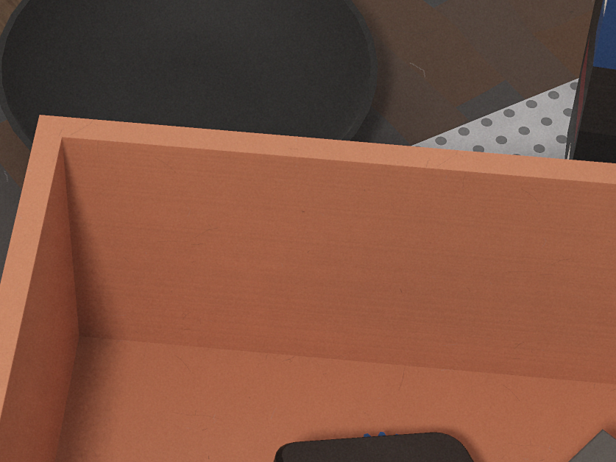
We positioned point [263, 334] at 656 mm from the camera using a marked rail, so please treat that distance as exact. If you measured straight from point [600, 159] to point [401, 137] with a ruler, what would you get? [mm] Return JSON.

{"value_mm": 91}

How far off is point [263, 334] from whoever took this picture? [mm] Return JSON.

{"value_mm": 656}

